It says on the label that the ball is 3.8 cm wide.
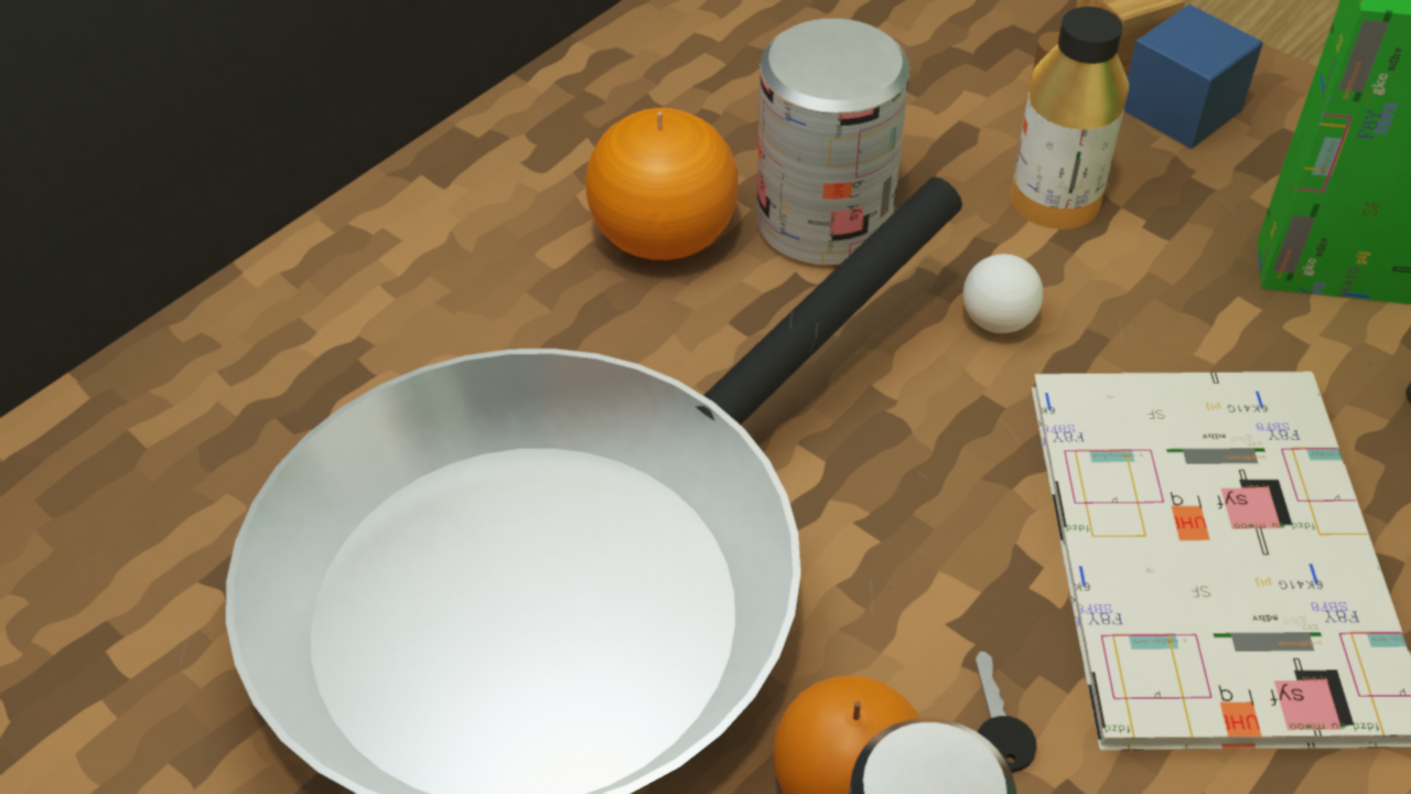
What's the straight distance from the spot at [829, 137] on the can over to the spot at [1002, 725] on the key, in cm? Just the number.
29.2
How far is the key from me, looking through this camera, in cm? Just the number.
66.5
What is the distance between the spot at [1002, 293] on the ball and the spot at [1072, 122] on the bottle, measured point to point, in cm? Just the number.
10
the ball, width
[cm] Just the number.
3.8
